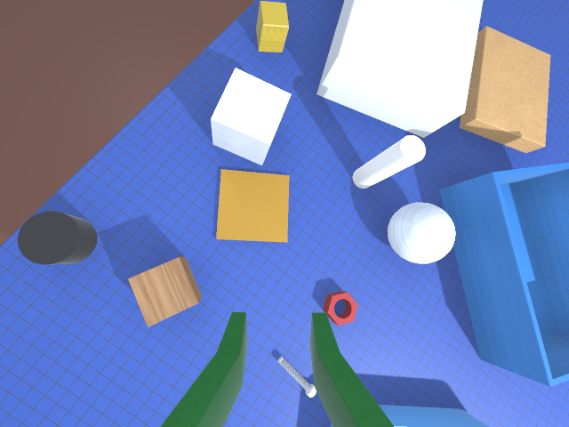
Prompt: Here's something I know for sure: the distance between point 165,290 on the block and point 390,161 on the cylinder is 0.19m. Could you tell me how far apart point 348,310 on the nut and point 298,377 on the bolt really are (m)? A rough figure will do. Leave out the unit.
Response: 0.07

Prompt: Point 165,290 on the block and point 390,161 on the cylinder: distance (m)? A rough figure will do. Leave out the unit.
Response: 0.19

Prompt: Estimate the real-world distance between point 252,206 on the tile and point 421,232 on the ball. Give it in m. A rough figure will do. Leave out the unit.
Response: 0.14

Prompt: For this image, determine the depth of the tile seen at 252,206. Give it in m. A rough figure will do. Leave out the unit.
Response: 0.25

